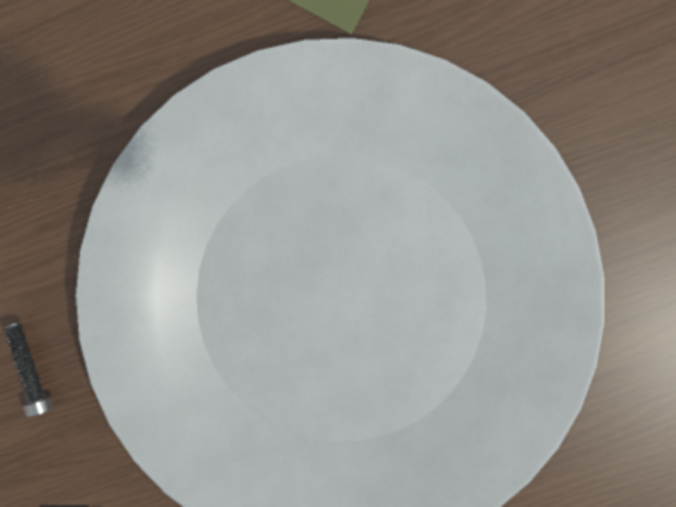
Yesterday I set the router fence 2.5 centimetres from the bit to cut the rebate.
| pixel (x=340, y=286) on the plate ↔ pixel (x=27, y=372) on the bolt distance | 17 centimetres |
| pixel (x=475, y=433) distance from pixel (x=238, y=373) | 12.9 centimetres |
